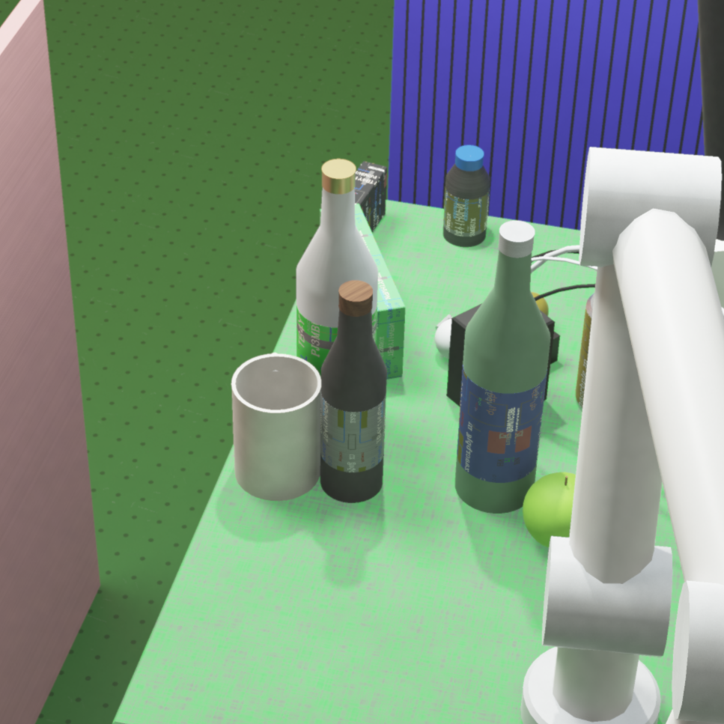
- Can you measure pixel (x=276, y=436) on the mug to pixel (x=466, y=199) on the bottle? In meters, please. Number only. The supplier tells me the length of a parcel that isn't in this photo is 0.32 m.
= 0.44
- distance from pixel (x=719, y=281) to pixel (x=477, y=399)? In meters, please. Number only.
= 0.31
